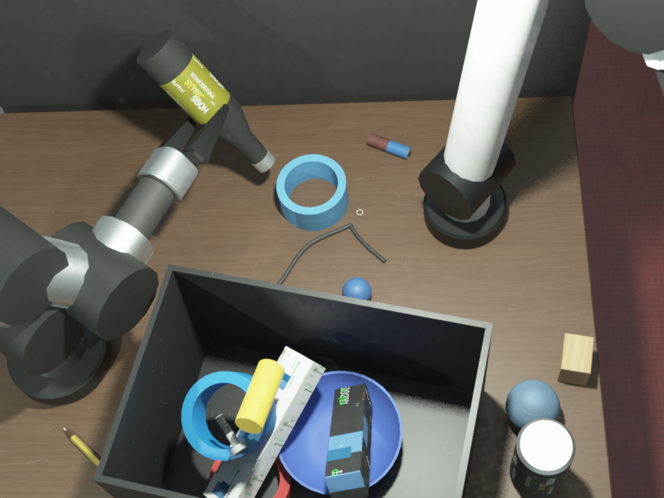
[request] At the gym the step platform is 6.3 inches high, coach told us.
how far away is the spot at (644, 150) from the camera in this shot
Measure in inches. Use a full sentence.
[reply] The range from the camera to the spot at (644, 150) is 86.8 inches.
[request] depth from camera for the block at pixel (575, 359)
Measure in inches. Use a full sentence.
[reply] The depth of the block at pixel (575, 359) is 48.8 inches.
